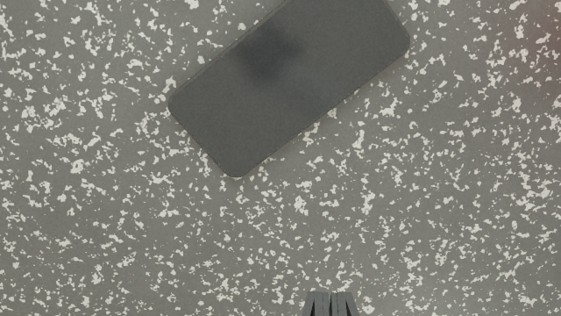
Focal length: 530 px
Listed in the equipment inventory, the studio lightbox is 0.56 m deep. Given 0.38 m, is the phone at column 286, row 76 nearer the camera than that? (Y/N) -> Y
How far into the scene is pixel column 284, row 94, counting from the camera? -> 0.33 m
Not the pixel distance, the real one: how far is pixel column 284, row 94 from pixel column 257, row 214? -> 0.09 m
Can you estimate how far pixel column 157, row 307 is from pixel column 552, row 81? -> 0.32 m
